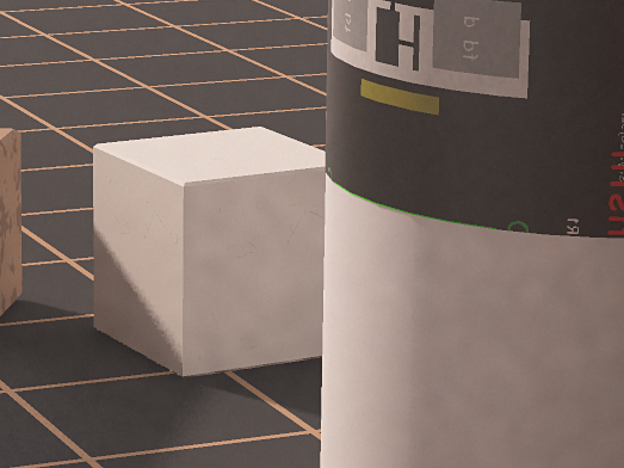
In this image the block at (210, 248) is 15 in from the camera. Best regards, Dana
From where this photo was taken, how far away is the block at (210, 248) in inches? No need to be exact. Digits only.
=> 15
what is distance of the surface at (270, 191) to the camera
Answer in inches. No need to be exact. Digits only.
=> 15
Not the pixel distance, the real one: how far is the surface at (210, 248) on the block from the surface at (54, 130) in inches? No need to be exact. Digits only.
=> 6
